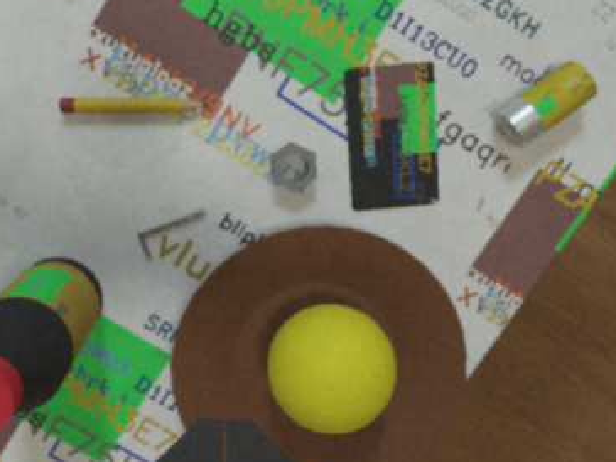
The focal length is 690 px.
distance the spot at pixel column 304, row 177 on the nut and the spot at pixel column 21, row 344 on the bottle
Somewhere around 187 millimetres.
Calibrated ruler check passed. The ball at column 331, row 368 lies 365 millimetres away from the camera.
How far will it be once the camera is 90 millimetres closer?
It works out to 275 millimetres.
